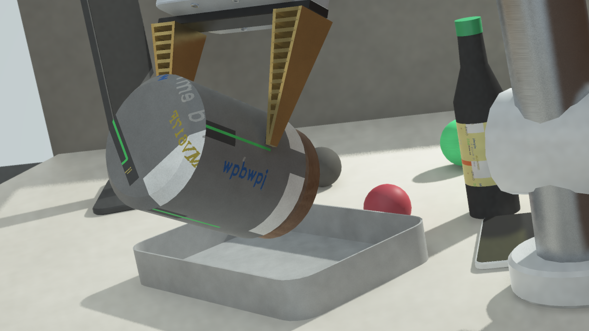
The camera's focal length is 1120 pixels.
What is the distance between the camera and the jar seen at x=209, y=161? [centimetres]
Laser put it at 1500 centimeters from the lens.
It looks closer to 61 centimeters, so I'd double-check that 1500 centimeters.
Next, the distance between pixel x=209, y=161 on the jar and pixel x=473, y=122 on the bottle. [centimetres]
70.9 centimeters
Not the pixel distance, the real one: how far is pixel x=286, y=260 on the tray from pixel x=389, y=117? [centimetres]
75.1 centimeters
